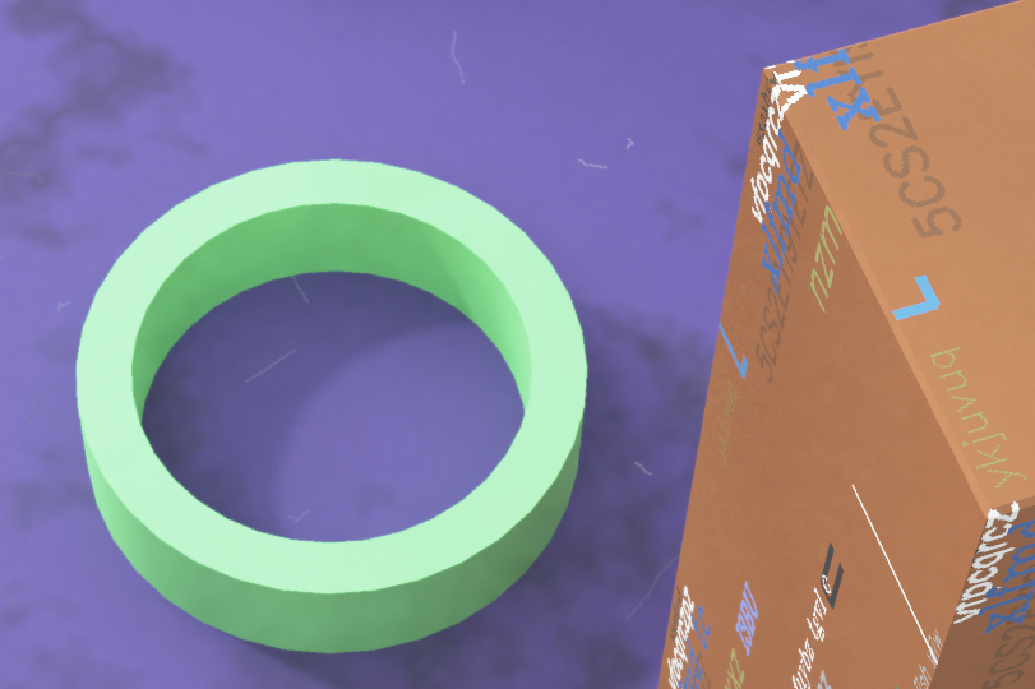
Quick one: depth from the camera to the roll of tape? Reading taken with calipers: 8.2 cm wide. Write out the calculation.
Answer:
Physical span = 8.2 cm (from the question)
Opposite edges: (77, 387), (581, 425)
Span in pixels = √((581 − 77)² + (425 − 387)²) = 505 px
Focal length ≈ 3050 px
Depth = focal length × physical span ÷ span in pixels = 3050 × 8.2 ÷ 505 = 49.5 cm
